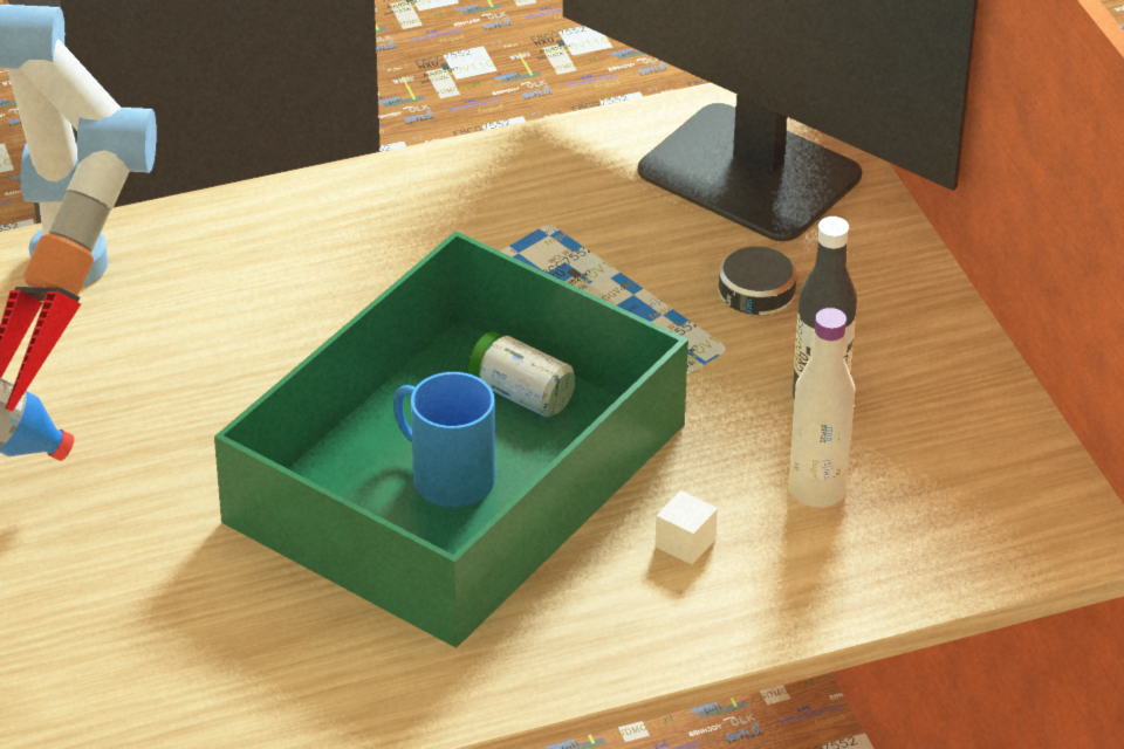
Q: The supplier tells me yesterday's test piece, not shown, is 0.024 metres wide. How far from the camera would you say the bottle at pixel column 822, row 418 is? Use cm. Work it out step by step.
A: Physical size ≈ 5.9 cm
Endpoints: (794, 405), (852, 409)
Size in the image = √((852 − 794)² + (409 − 405)²) = 58 px
Focal length ≈ 3370 px
Depth = focal length × physical size ÷ size in the image = 3370 × 5.9 ÷ 58 = 342.8 cm
